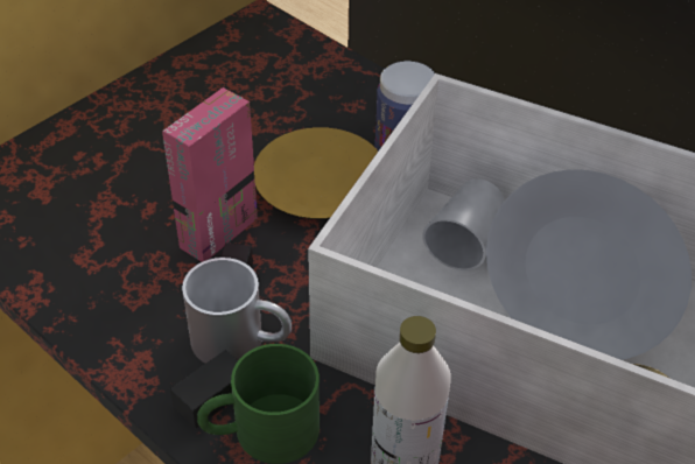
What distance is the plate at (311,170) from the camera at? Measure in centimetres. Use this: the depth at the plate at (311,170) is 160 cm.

160 cm

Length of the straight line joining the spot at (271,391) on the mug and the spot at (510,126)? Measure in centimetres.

47.6 cm

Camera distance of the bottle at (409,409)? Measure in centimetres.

110.2 cm

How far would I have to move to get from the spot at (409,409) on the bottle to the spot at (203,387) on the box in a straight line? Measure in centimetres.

29.7 cm

